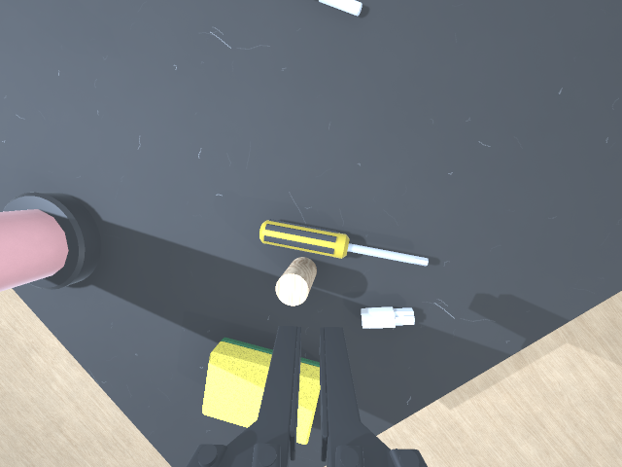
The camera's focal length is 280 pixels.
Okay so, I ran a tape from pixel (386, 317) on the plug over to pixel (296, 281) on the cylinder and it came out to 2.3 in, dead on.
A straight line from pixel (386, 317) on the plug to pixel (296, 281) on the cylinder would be 2.3 in long.
